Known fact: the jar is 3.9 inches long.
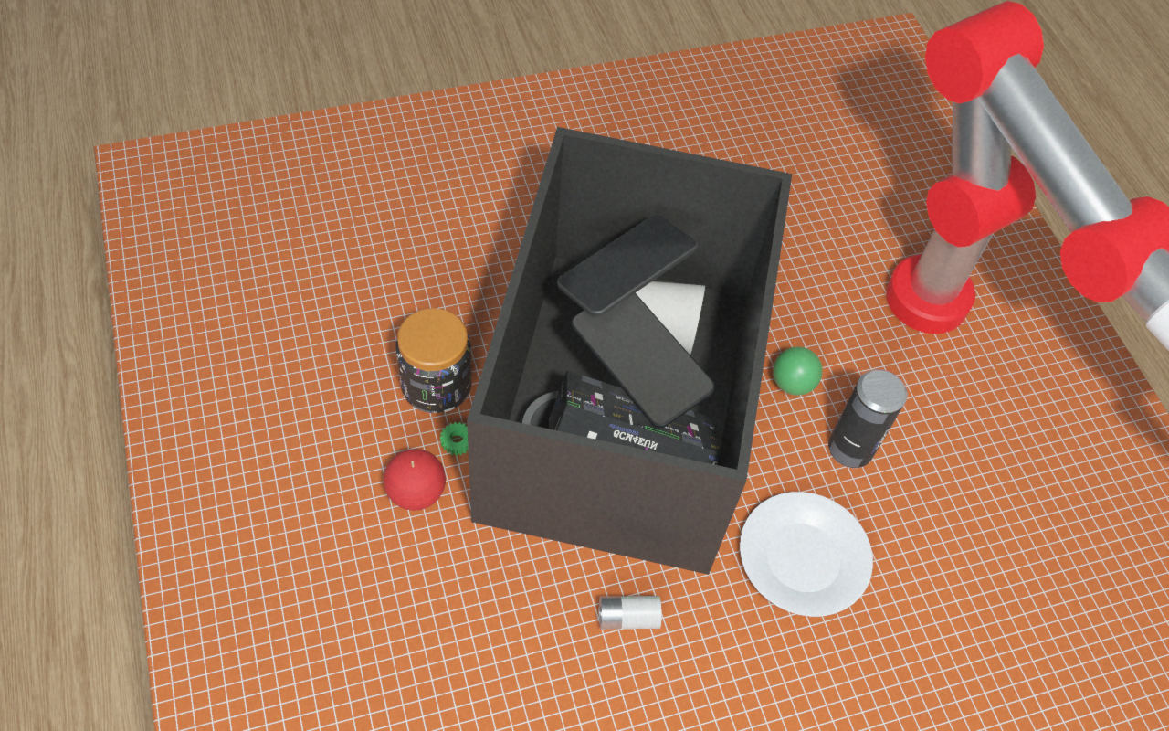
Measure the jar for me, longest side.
3.9 inches
